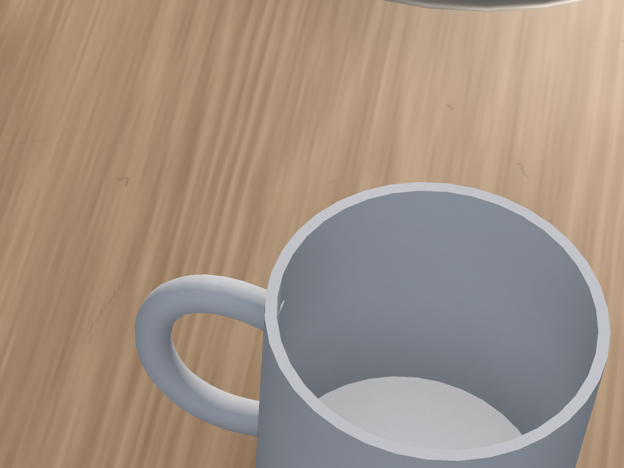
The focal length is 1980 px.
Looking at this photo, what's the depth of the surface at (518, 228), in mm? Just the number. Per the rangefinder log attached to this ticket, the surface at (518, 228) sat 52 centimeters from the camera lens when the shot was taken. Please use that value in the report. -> 520
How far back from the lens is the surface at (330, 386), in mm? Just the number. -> 579
